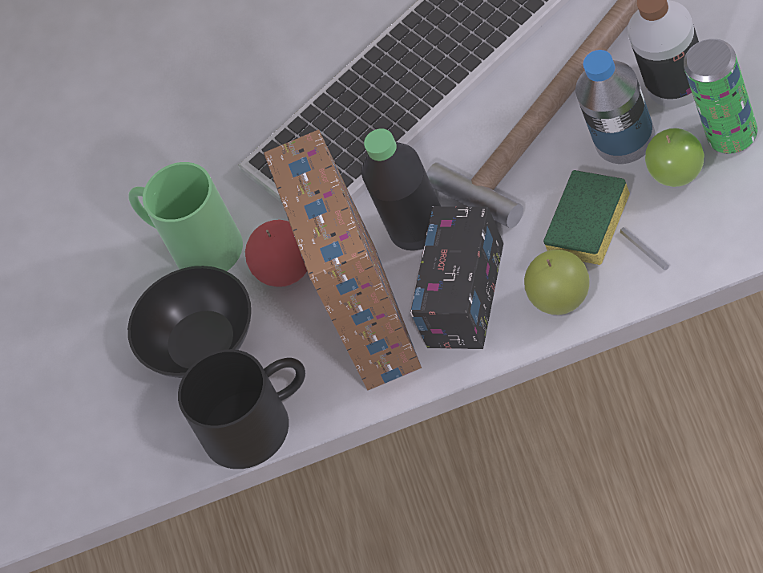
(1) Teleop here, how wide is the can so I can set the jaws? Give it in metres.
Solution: 0.05 meters
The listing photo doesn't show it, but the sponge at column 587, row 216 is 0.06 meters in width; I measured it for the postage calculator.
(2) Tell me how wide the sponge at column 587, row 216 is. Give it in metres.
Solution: 0.06 meters
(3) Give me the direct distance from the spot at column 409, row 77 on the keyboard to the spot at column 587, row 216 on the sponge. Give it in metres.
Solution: 0.27 meters
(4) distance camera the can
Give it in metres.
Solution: 3.32 meters
